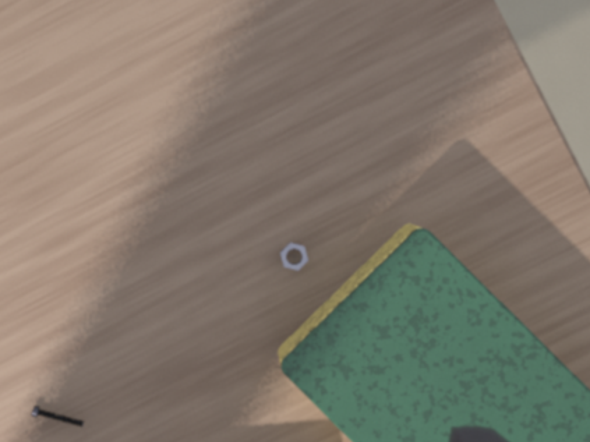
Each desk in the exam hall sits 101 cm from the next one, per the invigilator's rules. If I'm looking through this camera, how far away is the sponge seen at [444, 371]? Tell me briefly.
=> Somewhere near 36 cm.
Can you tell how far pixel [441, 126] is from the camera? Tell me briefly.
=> Close to 38.6 cm.
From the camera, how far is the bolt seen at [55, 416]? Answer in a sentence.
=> The bolt seen at [55, 416] sits about 38 cm away.
